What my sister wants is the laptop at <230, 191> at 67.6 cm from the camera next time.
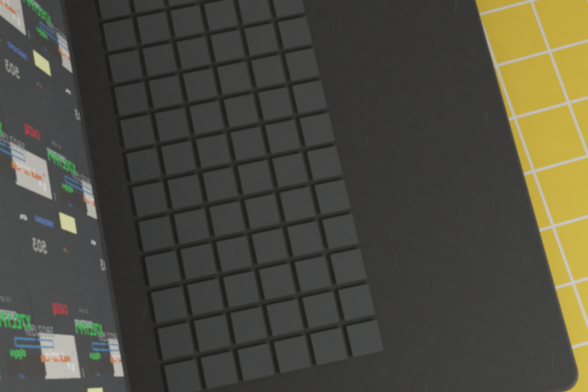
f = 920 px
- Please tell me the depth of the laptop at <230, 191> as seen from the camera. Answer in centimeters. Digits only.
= 49.1
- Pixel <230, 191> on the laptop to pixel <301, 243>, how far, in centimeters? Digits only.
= 4.7
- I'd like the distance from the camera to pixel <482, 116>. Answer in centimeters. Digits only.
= 50.1
